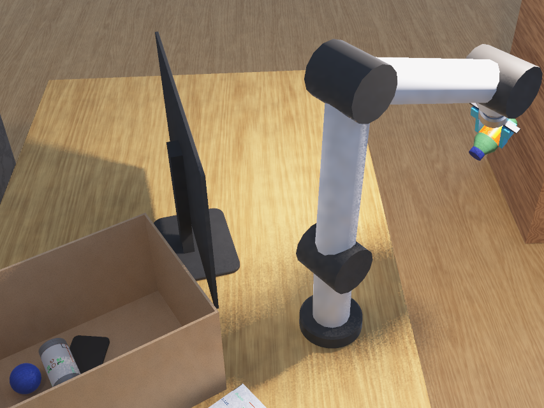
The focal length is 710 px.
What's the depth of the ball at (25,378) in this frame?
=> 128.7 cm.
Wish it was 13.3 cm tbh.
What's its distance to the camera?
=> 128.7 cm.
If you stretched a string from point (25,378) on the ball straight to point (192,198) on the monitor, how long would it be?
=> 45.7 cm.
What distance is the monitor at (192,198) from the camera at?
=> 140.4 cm.
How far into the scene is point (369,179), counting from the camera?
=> 179.2 cm.
